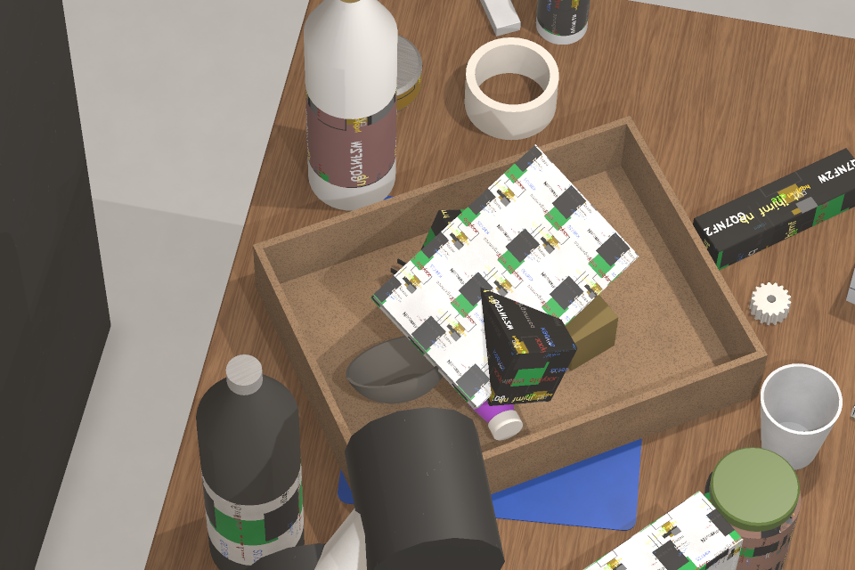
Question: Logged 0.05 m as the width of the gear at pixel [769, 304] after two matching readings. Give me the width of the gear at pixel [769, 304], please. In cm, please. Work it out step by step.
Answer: Actual span ≈ 5.0 cm (given)
So the width is 5.0 cm.
